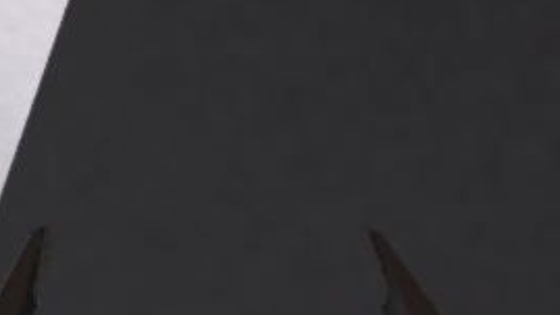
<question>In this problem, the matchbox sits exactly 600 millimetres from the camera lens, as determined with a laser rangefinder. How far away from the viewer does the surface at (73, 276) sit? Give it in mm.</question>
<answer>Around 656 millimetres.</answer>
